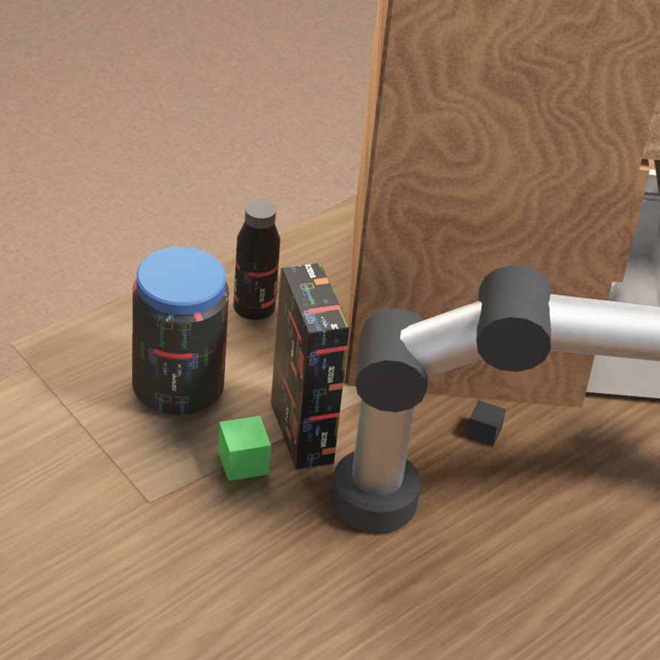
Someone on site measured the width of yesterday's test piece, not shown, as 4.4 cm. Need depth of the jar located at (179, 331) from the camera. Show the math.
True span: about 8.6 cm
Endpoints: (132, 330), (226, 330)
Span in pixels = 226 - 132 = 94 px
Focal length: about 1830 px
Depth = focal length * true span / span in pixels = 1830 * 8.6 / 94 = 167.4 cm
